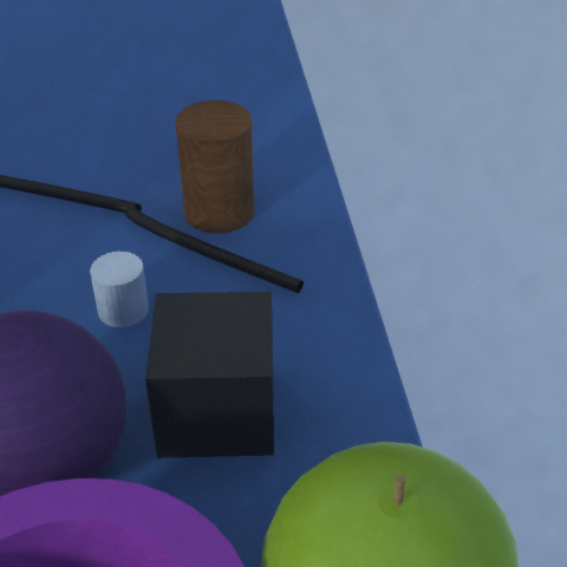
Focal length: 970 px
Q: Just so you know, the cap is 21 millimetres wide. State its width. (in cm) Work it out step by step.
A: Physical span = 2.1 cm (your figure)
There's nothing to calculate: the width is 2.1 cm.
